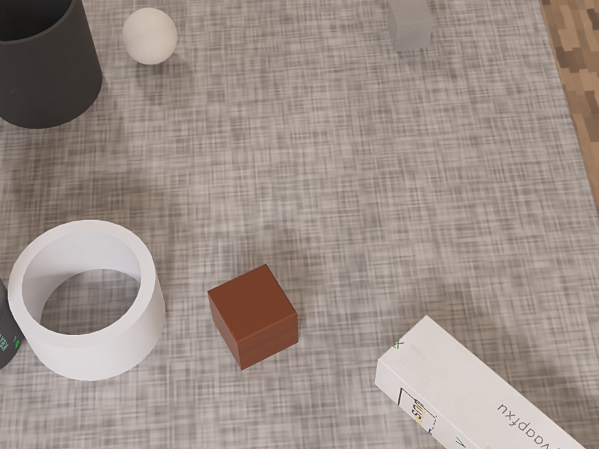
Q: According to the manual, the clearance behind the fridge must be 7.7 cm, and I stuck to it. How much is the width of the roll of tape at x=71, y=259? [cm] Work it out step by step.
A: Distance from the camera: about 60.2 cm
Endpoints: (16, 320), (157, 280)
Apparent size = sqrt((157 - 16)^2 + (320 - 280)^2) = 147 px
Focal length: about 960 px
Real size = distance from the camera * apparent size / focal length = 60.2 * 147 / 960 = 9.2 cm
